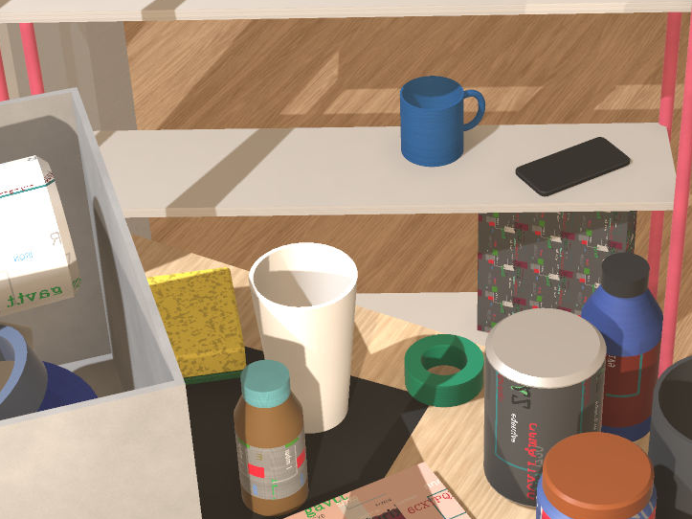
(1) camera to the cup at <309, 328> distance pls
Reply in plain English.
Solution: 115 centimeters or so.
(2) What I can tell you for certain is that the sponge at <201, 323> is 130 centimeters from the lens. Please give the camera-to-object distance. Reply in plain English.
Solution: 130 centimeters from the camera.
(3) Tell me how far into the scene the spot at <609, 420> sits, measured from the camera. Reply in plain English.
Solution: Depth: 121 centimeters.
